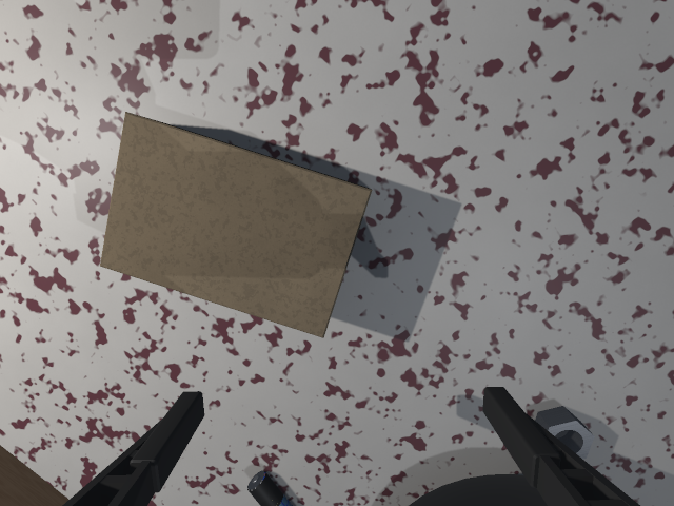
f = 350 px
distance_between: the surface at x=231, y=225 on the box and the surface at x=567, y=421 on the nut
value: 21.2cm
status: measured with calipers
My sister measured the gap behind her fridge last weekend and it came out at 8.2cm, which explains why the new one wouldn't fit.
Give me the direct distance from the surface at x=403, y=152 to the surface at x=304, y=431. 18.2cm
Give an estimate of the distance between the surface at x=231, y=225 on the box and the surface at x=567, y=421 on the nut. 21.2cm
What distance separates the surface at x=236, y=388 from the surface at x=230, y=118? 16.2cm
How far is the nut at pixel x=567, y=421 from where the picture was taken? 19.8cm
